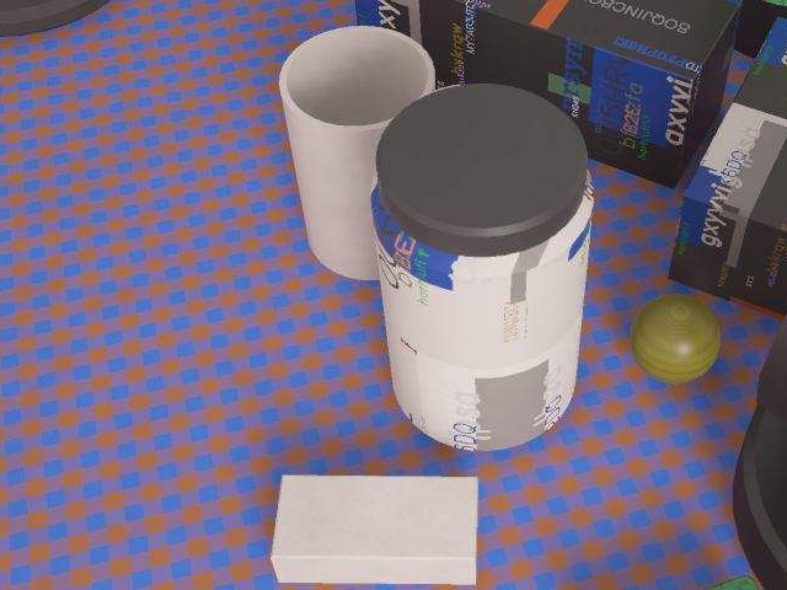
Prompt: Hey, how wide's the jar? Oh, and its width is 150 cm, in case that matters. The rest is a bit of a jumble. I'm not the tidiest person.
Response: About 7.7 cm, going by the photo. Is 150 cm a typo?

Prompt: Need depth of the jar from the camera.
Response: It's roughly 41.4 cm from the lens.

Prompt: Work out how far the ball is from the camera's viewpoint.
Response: About 50.9 cm.

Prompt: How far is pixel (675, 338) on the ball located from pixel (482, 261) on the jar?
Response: I'd say 12.8 cm.

